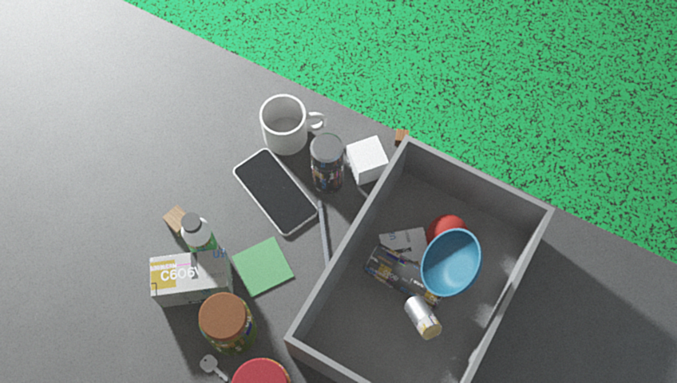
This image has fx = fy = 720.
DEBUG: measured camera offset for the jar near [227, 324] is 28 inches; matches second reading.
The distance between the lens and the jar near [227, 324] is 28 inches.
